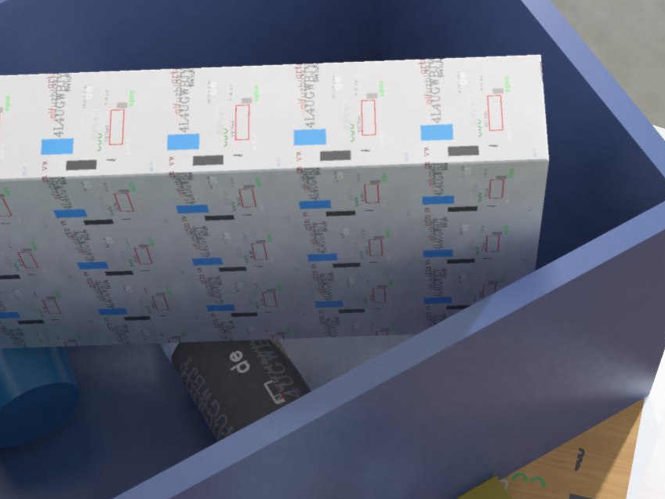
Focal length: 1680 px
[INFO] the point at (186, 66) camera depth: 40in
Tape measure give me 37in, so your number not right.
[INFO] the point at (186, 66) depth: 37in
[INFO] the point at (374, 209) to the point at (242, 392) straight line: 7in
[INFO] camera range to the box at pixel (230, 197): 29in
